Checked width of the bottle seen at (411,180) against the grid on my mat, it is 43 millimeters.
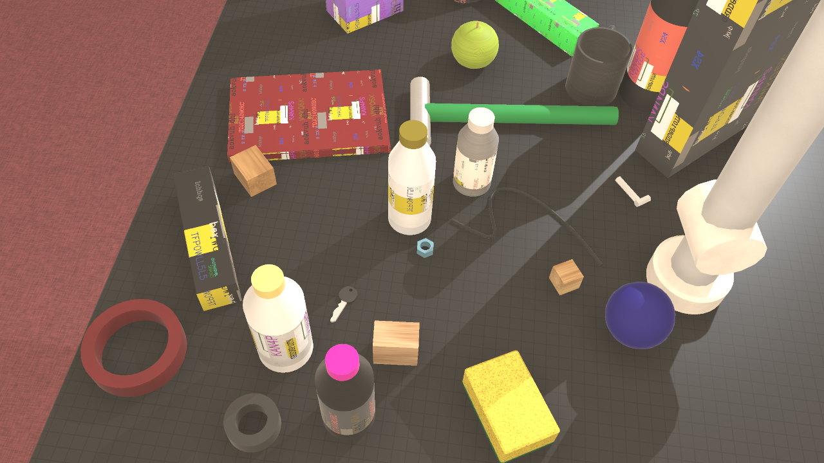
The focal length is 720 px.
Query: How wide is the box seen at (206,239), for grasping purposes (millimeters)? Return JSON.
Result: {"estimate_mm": 38}
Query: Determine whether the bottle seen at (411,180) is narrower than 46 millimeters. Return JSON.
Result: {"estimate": true}
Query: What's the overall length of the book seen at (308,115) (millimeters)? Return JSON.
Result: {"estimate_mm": 177}
